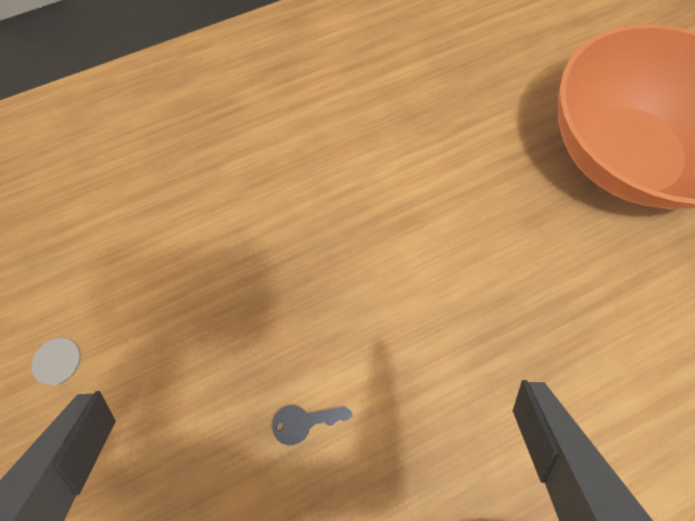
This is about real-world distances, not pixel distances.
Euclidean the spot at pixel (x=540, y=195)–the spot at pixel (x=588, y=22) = 16 cm
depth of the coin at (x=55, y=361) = 23 cm
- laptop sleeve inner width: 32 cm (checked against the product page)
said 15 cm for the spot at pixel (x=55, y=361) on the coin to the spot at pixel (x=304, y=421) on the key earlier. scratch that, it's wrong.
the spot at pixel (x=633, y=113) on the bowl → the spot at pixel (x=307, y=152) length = 22 cm
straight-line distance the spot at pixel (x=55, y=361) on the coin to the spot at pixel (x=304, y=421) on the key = 14 cm
